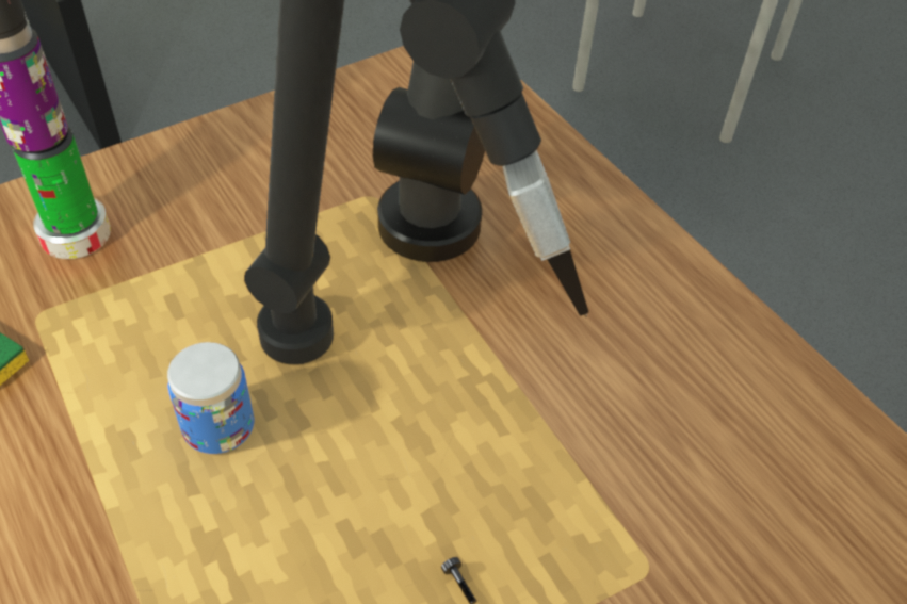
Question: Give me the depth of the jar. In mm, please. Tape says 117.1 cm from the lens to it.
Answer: 1171 mm.

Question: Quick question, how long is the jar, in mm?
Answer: 144 mm.

